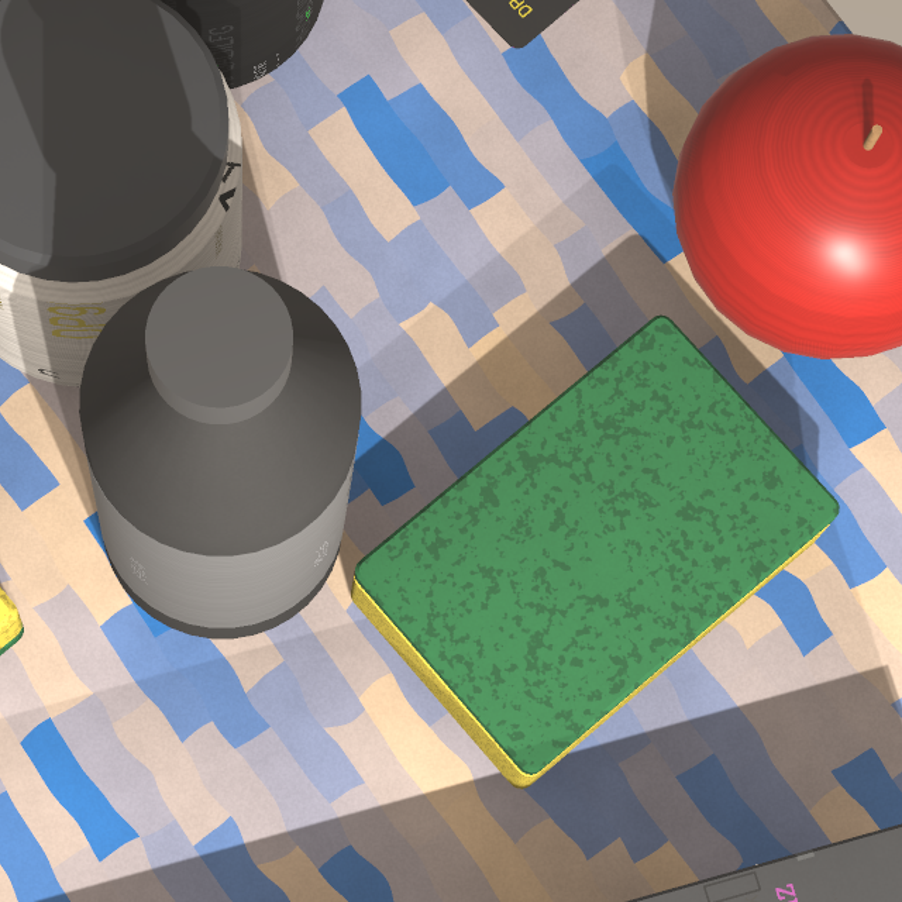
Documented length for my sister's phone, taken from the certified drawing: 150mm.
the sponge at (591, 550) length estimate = 106mm
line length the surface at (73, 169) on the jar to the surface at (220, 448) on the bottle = 94mm
